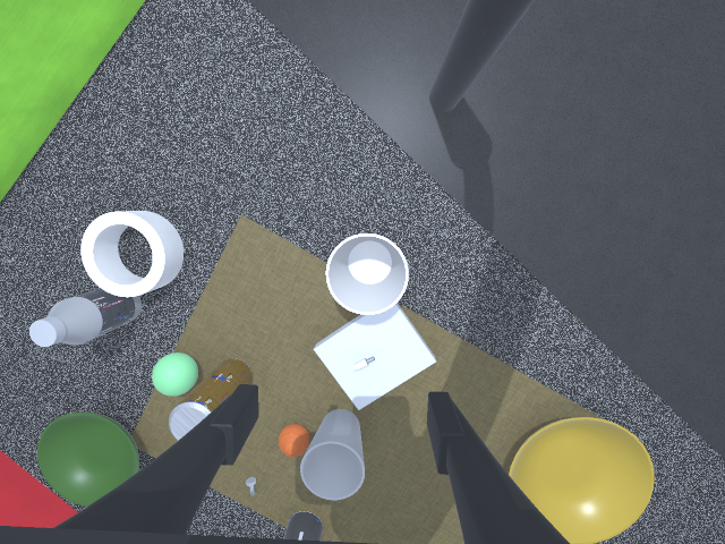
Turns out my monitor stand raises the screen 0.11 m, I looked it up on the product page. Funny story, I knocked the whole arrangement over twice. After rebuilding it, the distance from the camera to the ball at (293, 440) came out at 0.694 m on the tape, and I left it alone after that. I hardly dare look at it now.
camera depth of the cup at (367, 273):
0.684 m
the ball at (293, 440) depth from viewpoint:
0.694 m
